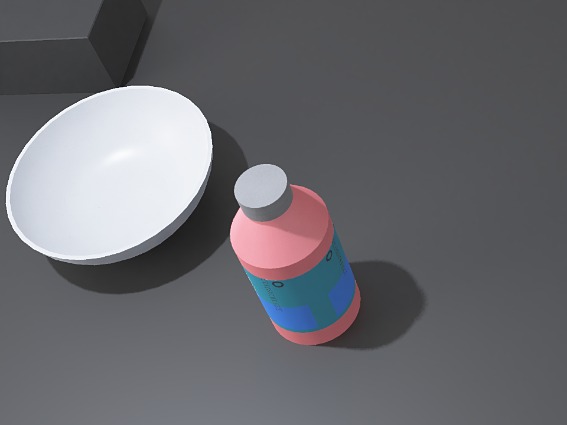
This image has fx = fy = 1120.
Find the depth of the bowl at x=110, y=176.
It's about 814 millimeters away.
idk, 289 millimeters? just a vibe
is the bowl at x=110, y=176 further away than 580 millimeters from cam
yes
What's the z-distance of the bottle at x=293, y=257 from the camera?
Around 620 millimeters.
